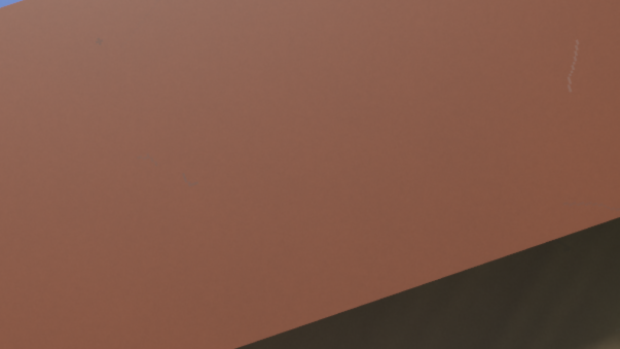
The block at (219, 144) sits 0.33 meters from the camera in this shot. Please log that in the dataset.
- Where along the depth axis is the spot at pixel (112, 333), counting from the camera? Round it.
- 0.33 meters
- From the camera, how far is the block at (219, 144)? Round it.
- 0.33 meters
